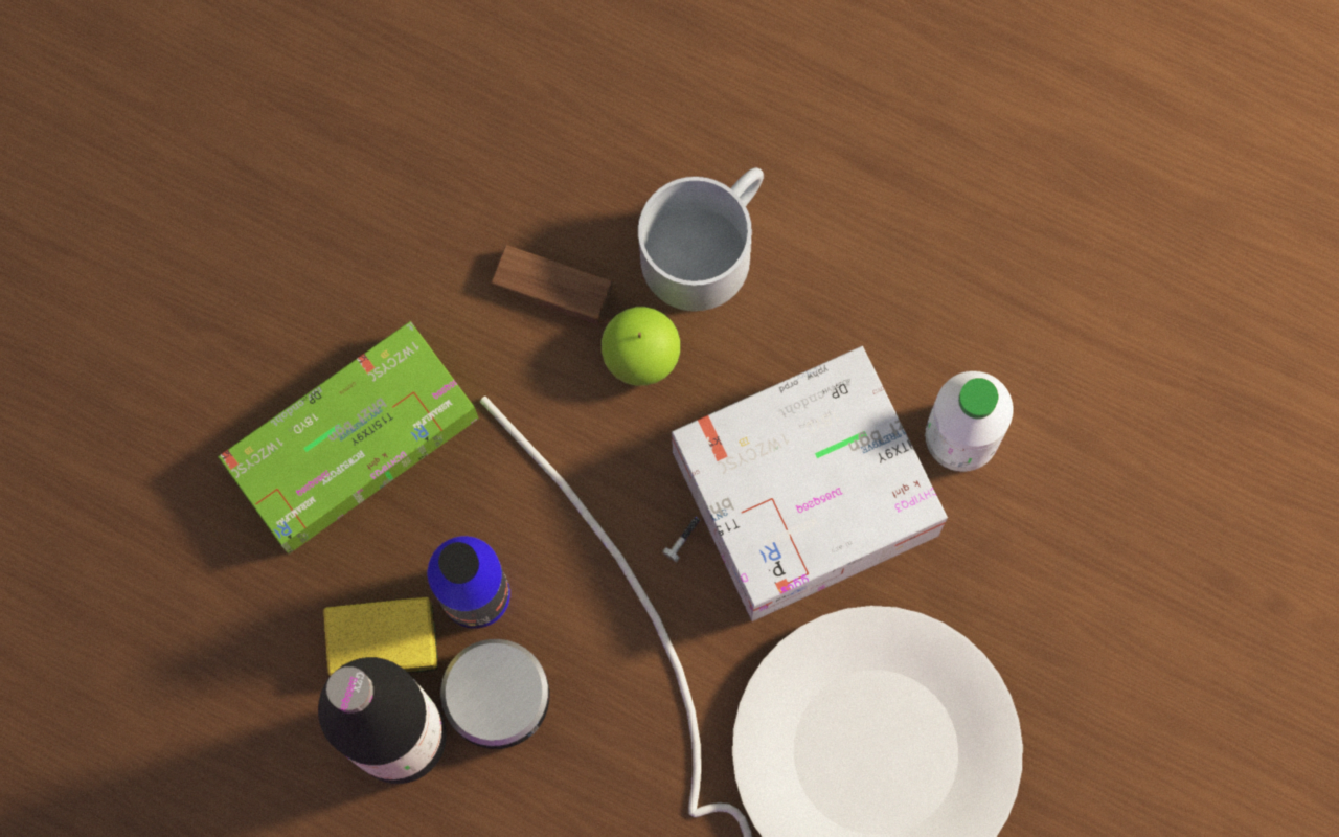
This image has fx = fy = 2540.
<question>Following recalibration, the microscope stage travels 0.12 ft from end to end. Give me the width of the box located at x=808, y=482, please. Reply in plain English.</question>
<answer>Just about 0.6 ft.</answer>
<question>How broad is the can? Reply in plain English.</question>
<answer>My estimate is 0.3 ft.</answer>
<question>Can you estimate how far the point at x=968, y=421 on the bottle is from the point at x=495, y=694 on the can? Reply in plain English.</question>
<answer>1.4 ft</answer>
